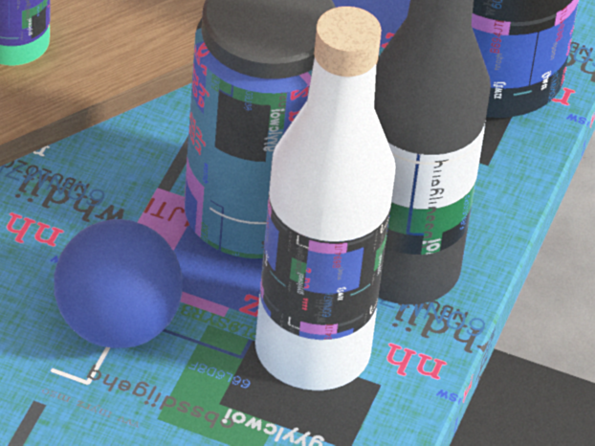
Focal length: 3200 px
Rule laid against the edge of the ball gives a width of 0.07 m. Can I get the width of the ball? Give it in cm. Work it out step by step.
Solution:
Real size = 7.0 cm (given)
No estimate is needed, so the answer is 7.0 cm.
